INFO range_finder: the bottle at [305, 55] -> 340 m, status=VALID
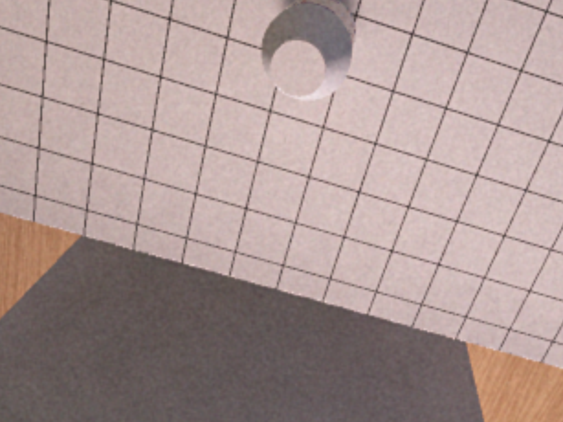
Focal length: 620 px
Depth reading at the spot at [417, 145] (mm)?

508 millimetres

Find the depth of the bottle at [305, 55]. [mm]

It looks closer to 342 millimetres, so I'd double-check that 340 m.

